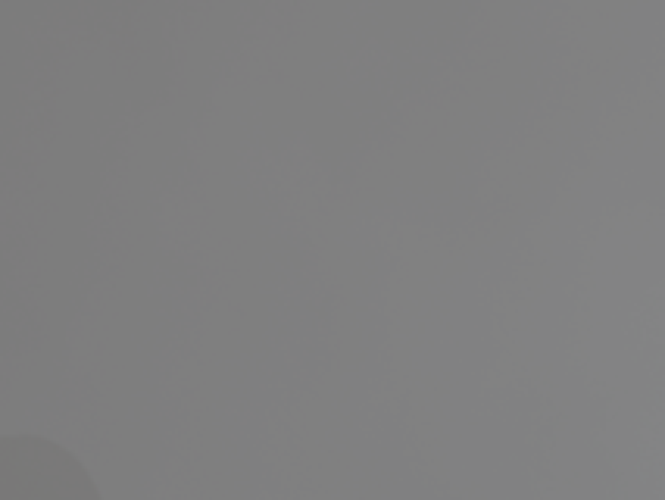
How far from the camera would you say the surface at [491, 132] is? 8.5 inches
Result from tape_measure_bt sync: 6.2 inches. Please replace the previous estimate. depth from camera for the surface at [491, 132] 6.2 inches
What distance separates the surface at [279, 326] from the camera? 6.4 inches
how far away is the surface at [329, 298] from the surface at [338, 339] 0.2 inches
